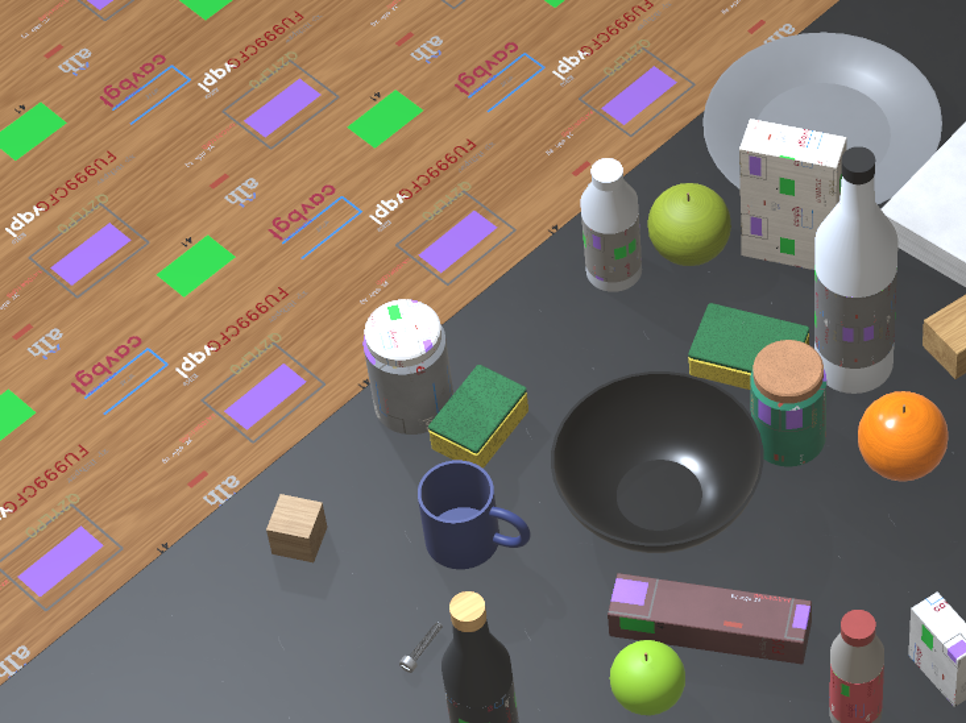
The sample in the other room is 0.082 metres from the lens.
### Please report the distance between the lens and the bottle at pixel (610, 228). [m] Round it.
3.2 metres.

